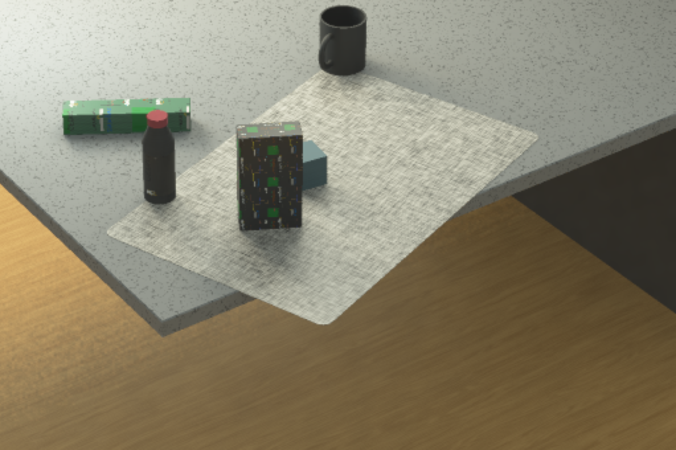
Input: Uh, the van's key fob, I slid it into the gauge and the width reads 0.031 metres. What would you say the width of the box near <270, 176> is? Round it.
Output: about 0.1 metres
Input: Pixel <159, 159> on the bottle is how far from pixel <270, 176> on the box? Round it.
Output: about 0.2 metres
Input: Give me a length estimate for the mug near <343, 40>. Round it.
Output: about 0.1 metres
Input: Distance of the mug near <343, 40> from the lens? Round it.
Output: about 3.6 metres
